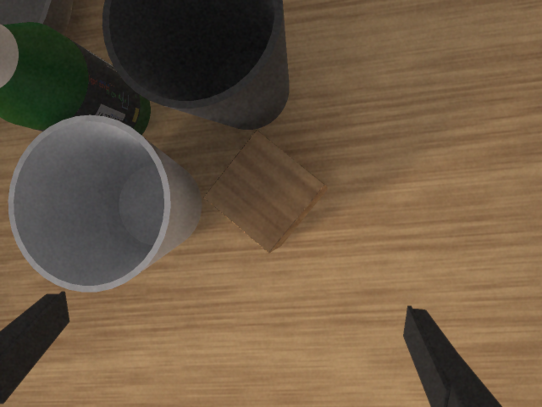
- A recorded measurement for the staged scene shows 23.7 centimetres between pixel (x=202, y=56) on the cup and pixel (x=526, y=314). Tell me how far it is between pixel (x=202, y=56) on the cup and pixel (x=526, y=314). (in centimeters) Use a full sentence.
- In the real scene, pixel (x=202, y=56) on the cup and pixel (x=526, y=314) are separated by 23.7 centimetres, point to point.
